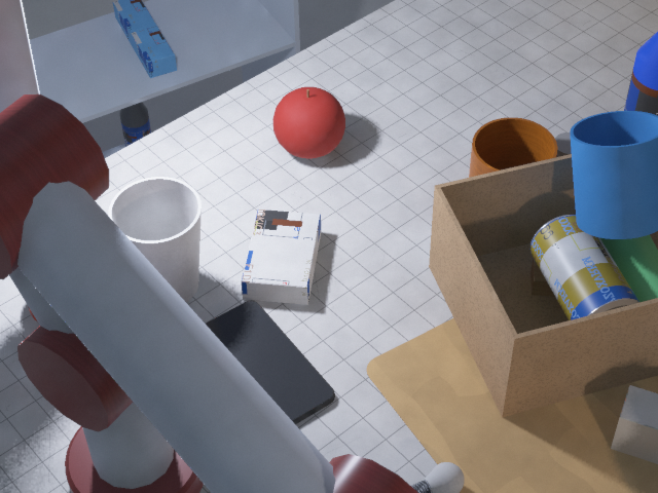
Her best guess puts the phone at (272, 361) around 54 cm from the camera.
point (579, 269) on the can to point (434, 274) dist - 17 cm.
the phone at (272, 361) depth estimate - 118 cm.
